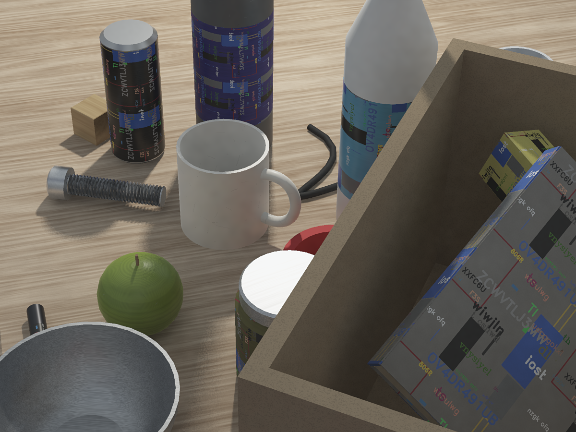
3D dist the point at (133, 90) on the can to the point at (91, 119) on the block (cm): 8.2
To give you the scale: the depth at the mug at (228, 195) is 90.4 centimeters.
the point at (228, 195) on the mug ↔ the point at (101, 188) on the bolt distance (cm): 13.2
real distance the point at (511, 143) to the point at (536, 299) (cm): 12.5
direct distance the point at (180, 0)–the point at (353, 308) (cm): 66.3
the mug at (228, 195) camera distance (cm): 90.4
